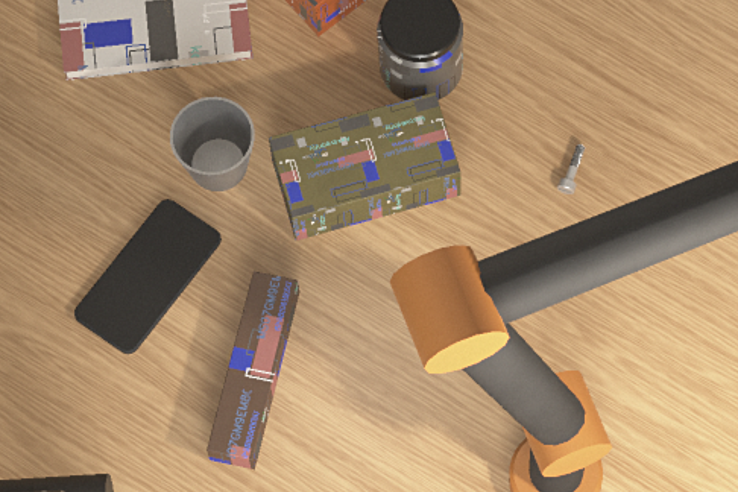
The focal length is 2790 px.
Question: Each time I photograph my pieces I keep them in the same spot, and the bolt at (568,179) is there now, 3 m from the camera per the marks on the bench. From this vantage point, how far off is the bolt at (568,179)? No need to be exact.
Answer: 3 m

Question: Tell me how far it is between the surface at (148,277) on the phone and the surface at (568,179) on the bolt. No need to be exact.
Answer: 0.5 m

